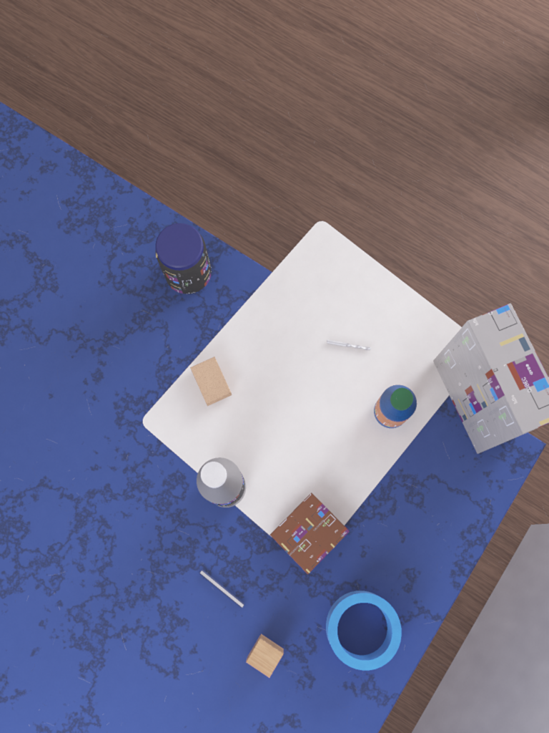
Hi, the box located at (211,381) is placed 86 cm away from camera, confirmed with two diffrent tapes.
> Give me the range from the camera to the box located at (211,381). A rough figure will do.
86 cm
